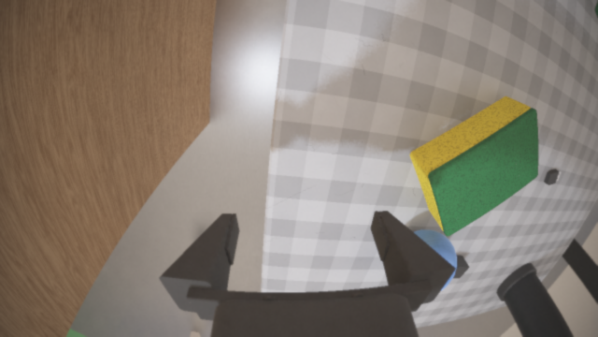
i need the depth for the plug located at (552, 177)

Around 8.2 inches.

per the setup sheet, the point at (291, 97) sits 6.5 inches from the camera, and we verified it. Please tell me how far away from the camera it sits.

6.5 inches.

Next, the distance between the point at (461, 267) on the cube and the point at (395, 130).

Around 7.4 inches.

